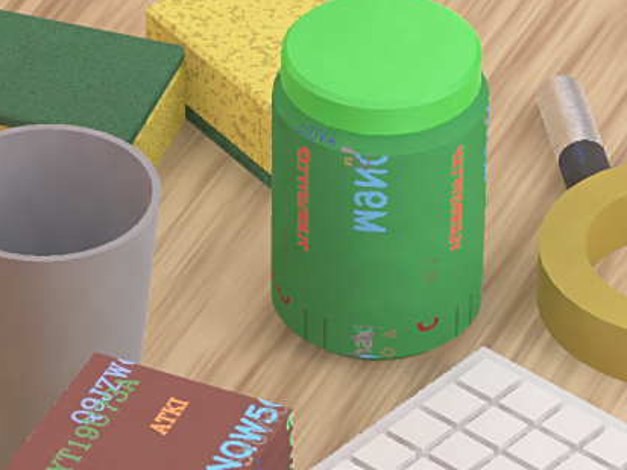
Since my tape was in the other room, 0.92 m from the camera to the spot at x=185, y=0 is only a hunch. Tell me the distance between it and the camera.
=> 1.99 m
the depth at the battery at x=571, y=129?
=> 1.96 m
